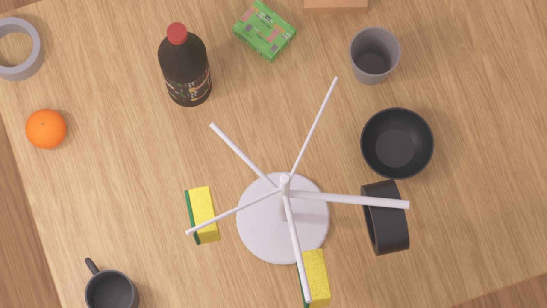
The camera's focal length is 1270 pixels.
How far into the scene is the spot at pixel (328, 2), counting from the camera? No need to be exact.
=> 2.2 m
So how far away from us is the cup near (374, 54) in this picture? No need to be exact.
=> 2.2 m
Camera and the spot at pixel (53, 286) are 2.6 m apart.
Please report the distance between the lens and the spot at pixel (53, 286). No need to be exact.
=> 2.6 m
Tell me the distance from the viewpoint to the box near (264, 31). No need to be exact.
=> 2 m
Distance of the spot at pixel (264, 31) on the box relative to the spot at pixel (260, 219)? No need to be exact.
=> 0.3 m
